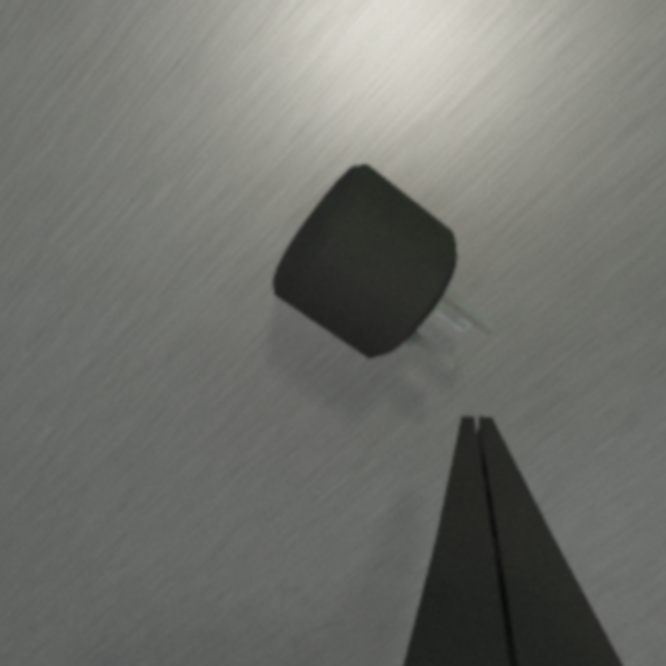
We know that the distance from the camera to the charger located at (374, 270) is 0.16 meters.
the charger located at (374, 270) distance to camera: 0.16 meters
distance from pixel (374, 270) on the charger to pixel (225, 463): 0.112 meters
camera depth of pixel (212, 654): 0.291 meters
